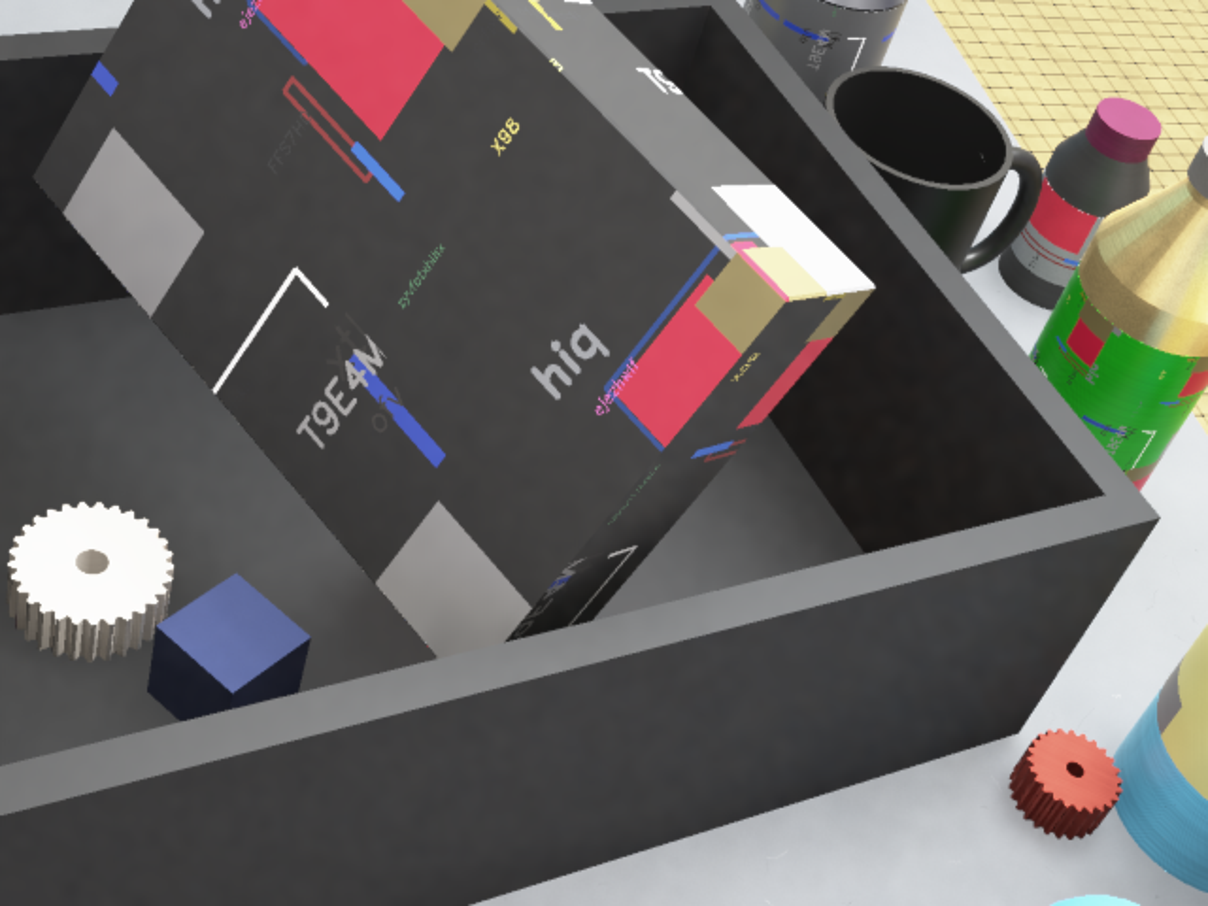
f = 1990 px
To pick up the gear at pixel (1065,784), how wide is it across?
34mm.
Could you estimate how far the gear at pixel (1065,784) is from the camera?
696mm.
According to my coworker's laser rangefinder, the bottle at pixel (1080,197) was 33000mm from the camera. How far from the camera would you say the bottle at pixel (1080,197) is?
That 33000mm doesn't fit this picture. I'd estimate 876mm.
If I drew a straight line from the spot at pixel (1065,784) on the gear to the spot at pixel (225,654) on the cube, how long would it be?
294mm.
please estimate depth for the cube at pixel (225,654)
622mm.
